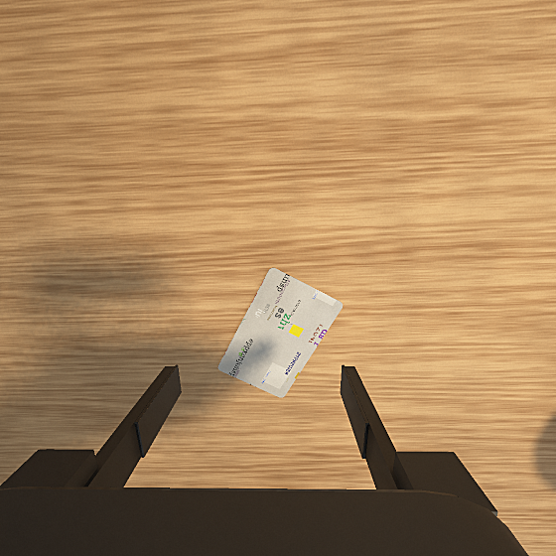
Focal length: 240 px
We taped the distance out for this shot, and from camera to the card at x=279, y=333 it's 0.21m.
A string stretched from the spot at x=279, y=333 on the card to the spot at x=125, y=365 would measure 0.151m.
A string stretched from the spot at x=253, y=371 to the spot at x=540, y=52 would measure 0.31m.
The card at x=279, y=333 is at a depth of 0.21m.
